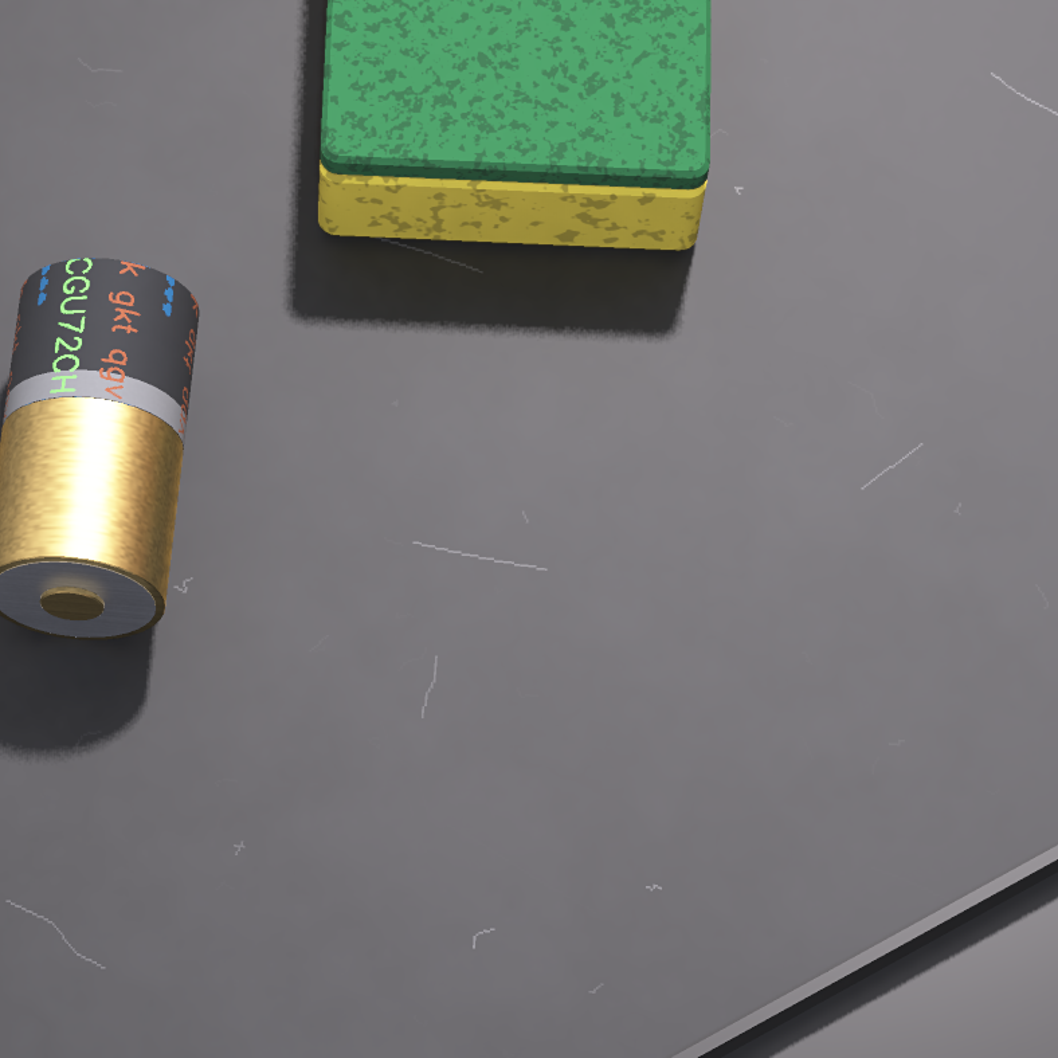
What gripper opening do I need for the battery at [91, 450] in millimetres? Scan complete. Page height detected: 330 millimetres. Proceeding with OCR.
Around 32 millimetres, I'd say.
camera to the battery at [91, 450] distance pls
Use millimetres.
Roughly 862 millimetres from the viewpoint.
